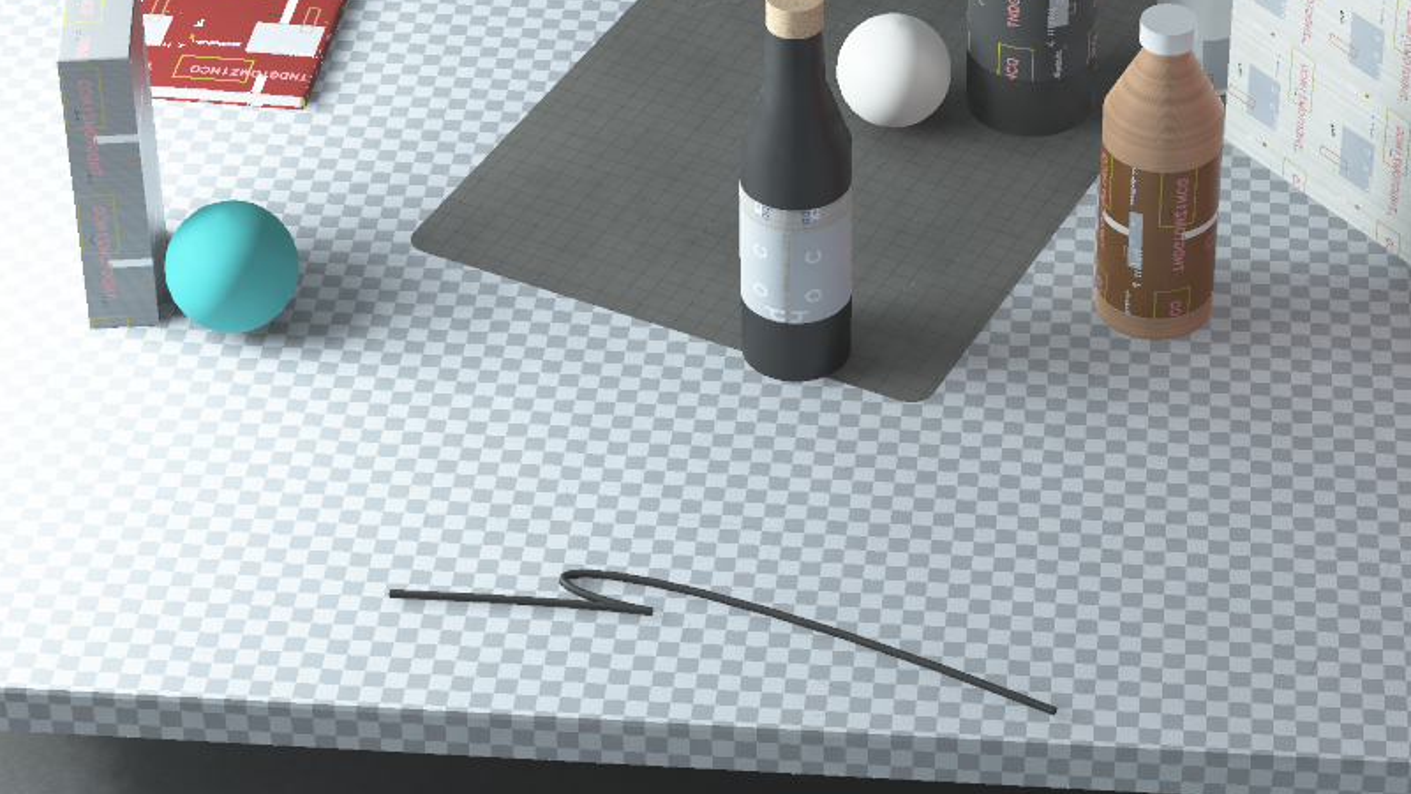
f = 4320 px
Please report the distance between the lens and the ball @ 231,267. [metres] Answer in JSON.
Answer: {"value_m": 2.32}
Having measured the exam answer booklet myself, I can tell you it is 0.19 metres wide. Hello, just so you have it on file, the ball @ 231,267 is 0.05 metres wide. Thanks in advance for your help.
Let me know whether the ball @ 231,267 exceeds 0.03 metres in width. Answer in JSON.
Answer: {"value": true}
